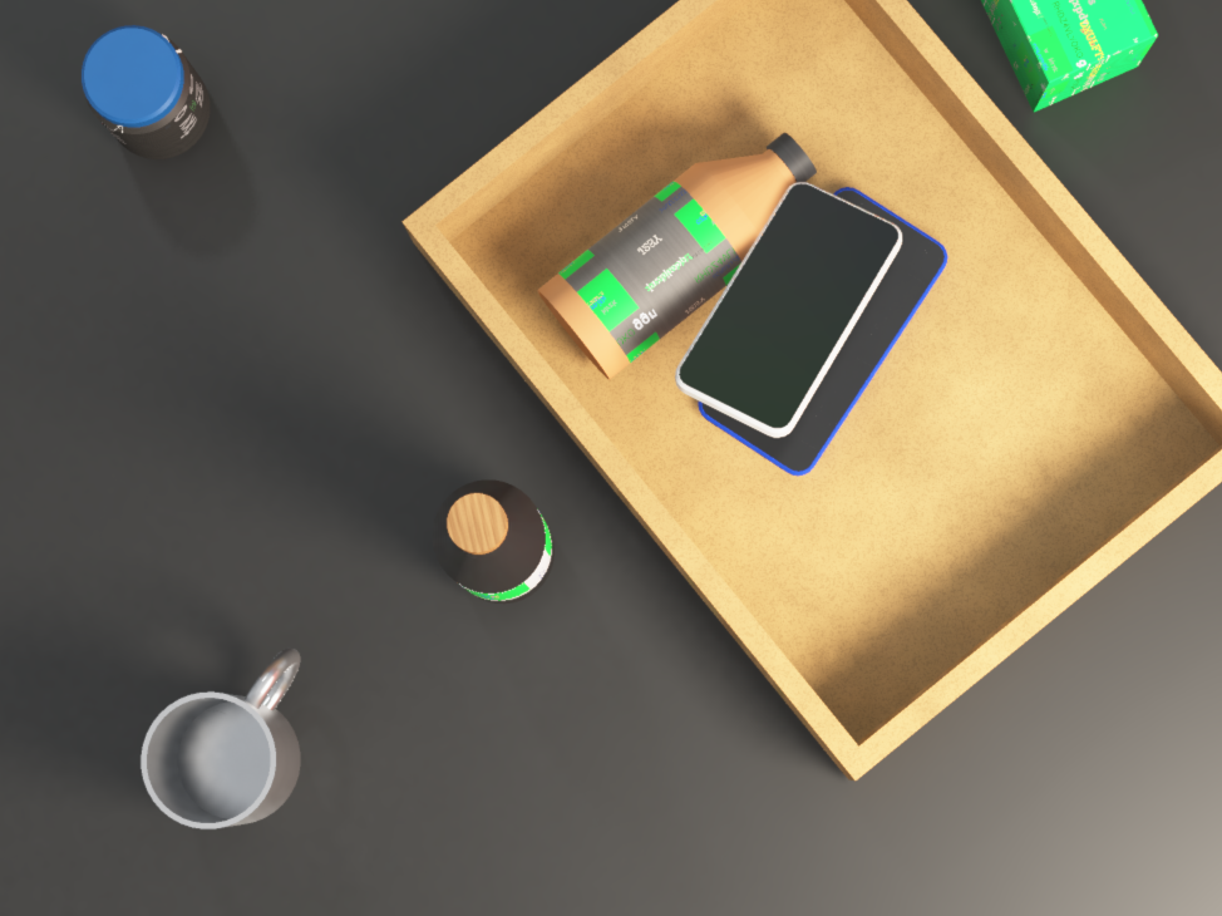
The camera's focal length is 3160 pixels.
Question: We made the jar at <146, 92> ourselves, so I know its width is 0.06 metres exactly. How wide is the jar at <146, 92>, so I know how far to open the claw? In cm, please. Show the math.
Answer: Actual size = 6.0 cm (from the question)
Answer: 6.0 cm
